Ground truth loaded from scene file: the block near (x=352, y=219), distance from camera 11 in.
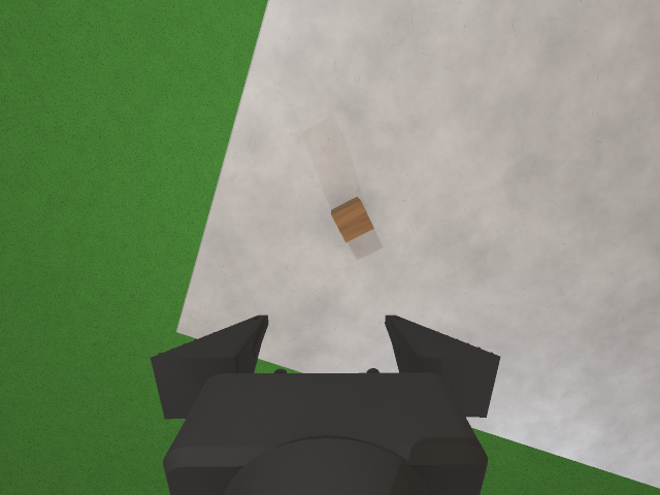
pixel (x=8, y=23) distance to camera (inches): 40.4
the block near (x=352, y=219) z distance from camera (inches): 11
